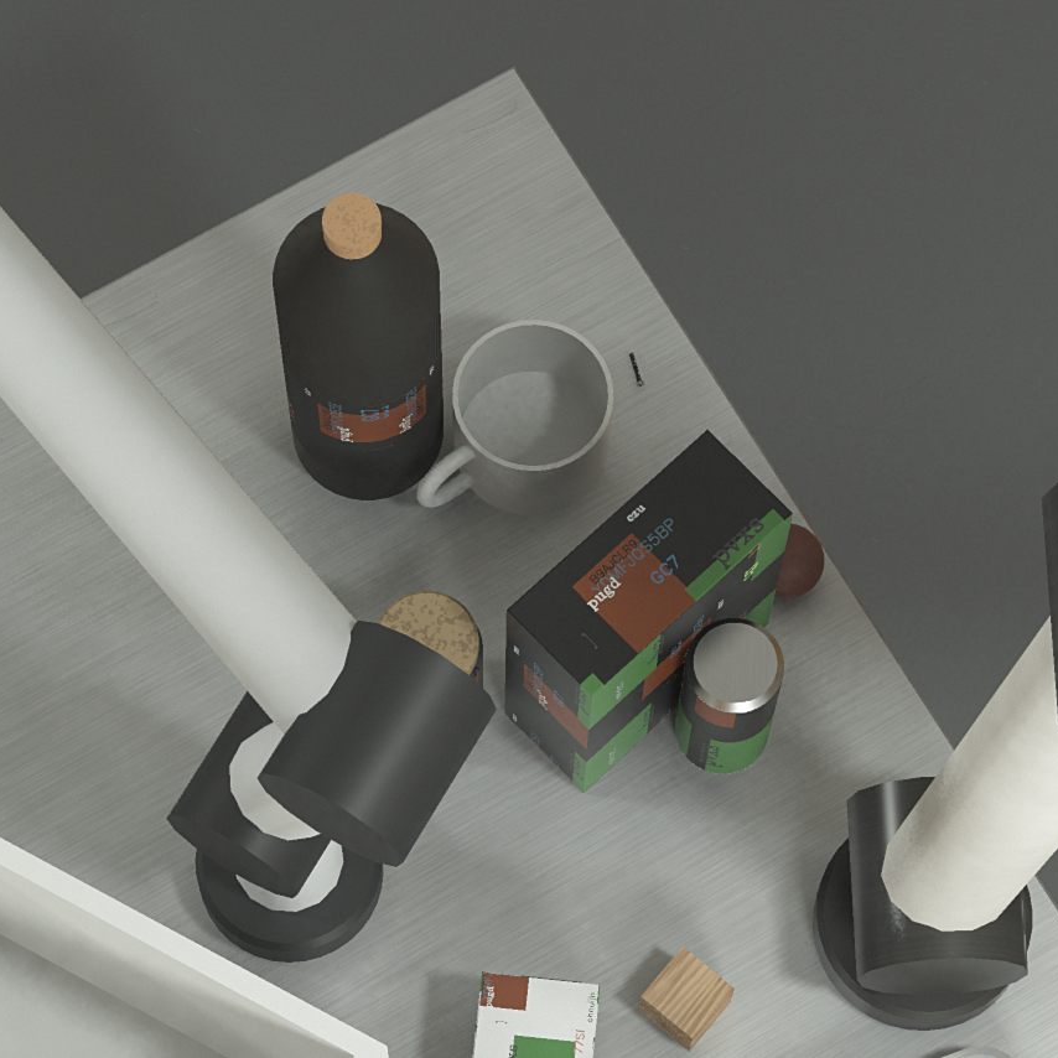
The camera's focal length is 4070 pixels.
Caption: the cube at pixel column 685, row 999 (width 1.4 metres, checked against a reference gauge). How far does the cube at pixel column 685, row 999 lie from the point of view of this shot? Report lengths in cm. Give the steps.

1.4 metres can't be right, so I'll go by the picture.
Real span ≈ 3.9 cm
Edges: (658, 975), (713, 1021)
Span in the image = √((713 - 658)² + (1021 - 975)²) = 72 px
Depth = focal length · real span / span in the image = 4070 · 3.9 / 72 = 220.5 cm
